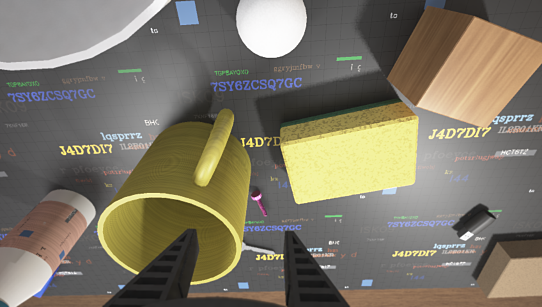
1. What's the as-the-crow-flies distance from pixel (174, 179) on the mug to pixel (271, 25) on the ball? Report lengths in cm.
~9.9 centimetres
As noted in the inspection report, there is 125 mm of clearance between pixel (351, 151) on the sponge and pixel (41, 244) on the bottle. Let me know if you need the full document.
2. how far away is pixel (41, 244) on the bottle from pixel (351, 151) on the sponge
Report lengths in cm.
12.5 centimetres
